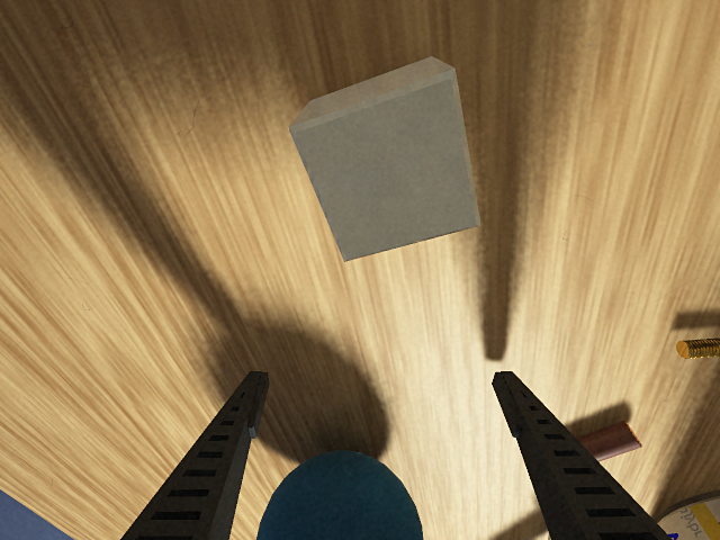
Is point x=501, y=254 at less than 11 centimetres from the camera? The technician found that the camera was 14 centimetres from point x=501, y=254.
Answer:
no
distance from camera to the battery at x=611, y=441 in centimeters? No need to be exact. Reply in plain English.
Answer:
The battery at x=611, y=441 has a depth from the camera of 19 centimetres.
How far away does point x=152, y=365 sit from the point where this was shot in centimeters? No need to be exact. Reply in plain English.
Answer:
Seen from the camera, point x=152, y=365 lies at a depth of 18 centimetres.
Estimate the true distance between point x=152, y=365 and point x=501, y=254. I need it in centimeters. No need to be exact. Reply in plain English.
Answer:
A straight line from point x=152, y=365 to point x=501, y=254 would be 17 centimetres long.
